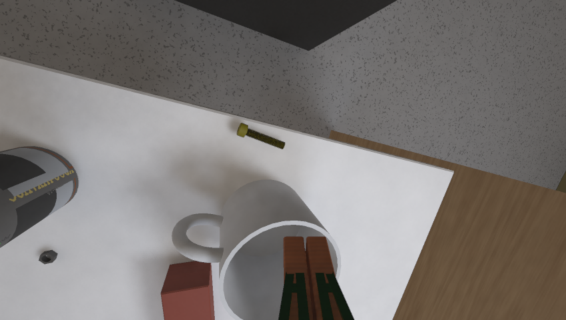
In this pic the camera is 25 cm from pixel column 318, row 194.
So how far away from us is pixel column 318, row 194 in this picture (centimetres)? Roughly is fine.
25 cm

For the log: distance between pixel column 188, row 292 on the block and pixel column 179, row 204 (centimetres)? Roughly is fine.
8 cm

